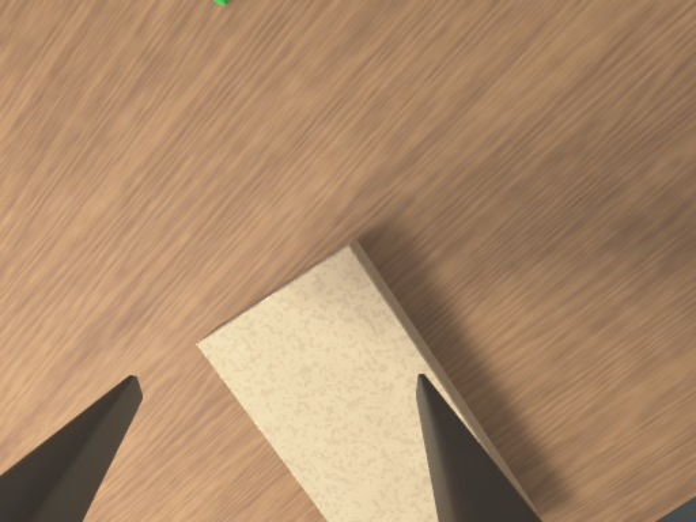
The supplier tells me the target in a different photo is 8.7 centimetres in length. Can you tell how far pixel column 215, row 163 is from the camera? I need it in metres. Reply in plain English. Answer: About 0.219 m.
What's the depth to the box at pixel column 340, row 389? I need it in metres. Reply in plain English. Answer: Somewhere near 0.208 m.
